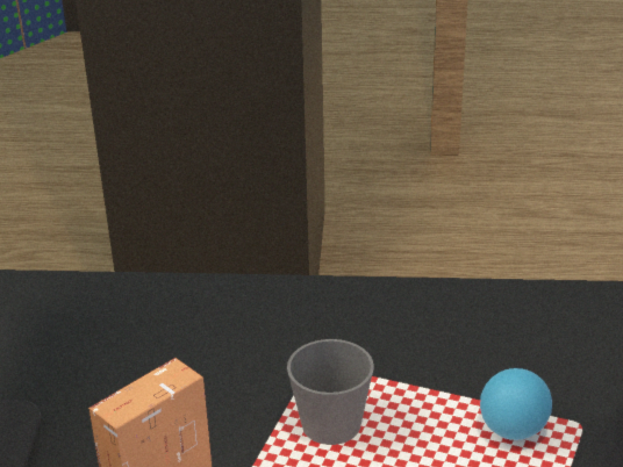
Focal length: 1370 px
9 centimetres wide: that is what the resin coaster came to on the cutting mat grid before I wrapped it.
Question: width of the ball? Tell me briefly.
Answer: roughly 6.8 centimetres

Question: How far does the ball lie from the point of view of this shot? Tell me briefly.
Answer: Approximately 130.1 centimetres.

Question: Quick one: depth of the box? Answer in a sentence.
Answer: I'd say 117.8 centimetres.

